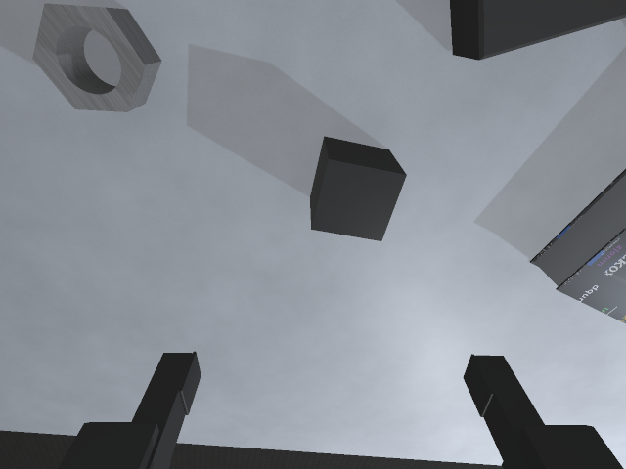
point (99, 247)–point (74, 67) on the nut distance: 105 mm
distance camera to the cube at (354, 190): 156 mm
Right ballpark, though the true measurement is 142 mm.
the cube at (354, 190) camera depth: 142 mm
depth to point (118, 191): 175 mm
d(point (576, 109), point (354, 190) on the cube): 114 mm
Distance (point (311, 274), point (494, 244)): 107 mm
